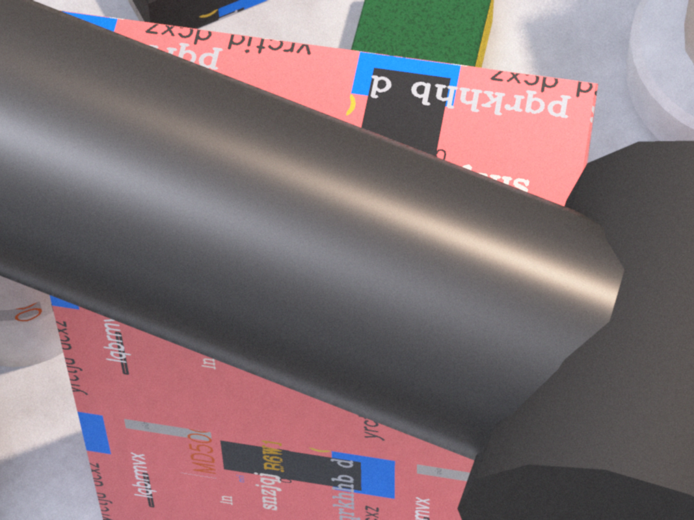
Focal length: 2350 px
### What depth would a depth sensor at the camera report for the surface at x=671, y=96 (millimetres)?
1164 mm

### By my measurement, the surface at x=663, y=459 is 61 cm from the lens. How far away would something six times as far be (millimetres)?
3660 mm

